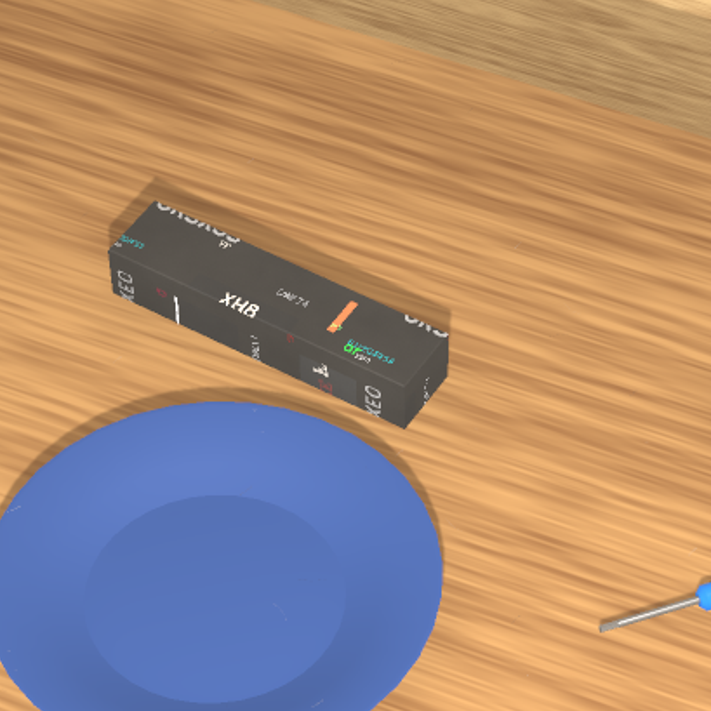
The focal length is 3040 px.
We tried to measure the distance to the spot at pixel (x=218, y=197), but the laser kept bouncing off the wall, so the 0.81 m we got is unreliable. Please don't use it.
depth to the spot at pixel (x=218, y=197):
1.78 m
